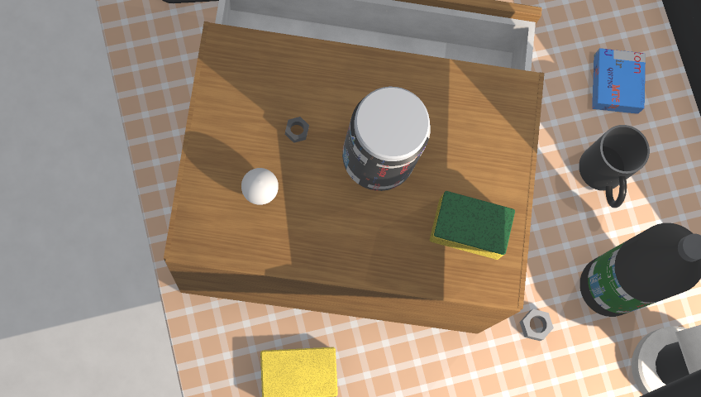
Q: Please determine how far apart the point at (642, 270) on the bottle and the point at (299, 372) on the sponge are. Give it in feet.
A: approx. 1.5 ft
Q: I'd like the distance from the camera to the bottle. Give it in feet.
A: approx. 4.3 ft
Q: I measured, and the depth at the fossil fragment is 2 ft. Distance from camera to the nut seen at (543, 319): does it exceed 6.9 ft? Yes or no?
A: no
